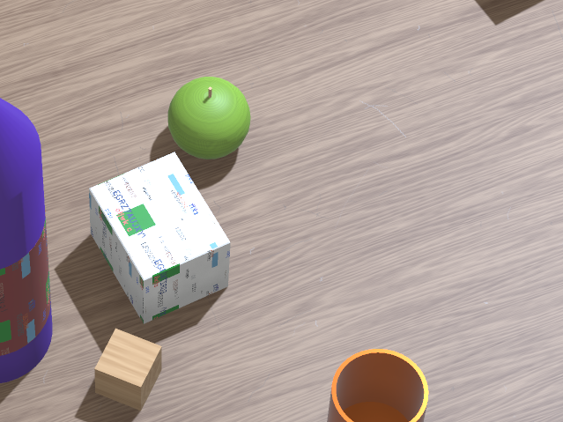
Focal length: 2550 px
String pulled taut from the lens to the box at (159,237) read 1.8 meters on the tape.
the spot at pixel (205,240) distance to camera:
1.8 meters
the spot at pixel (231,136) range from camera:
1.88 meters
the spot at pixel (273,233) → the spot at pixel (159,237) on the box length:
0.11 meters
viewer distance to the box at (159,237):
1.8 meters
